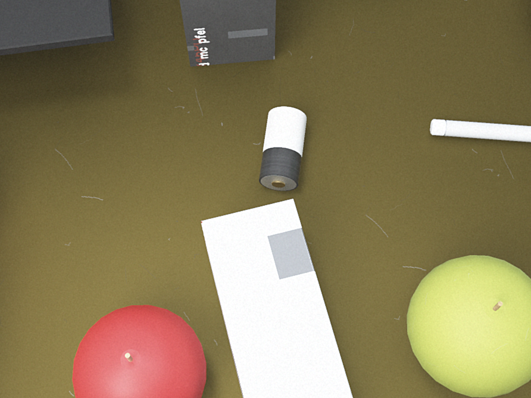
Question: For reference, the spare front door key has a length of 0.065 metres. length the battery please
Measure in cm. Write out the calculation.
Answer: Depth ≈ 51.0 cm
Edge pixels: (277, 189), (288, 107)
Span in the image = √((288 - 277)² + (189 - 107)²) = 83 px
Focal length ≈ 780 px
Actual span = depth × span in the image / focal length = 51.0 × 83 / 780 = 5.4 cm
